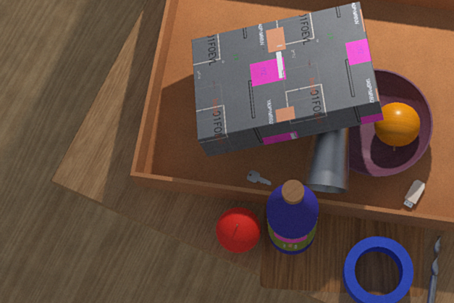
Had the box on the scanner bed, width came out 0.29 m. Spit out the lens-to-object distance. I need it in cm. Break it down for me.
True span = 29.0 cm (given)
Edge pixels: (195, 97), (371, 60)
Span in the image = √((371 - 195)² + (97 - 60)²) = 180 px
Focal length ≈ 910 px
Distance from the camera = focal length × true span / span in the image = 910 × 29.0 / 180 = 146.6 cm
